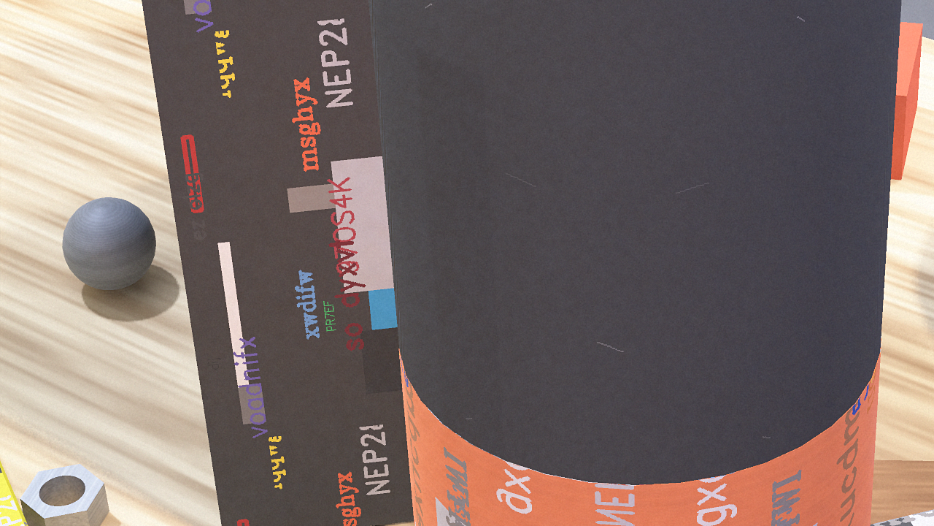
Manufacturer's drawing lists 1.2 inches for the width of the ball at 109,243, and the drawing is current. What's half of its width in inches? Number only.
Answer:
0.6
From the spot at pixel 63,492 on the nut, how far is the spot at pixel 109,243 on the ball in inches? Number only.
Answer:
4
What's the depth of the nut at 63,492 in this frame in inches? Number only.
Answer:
28.2
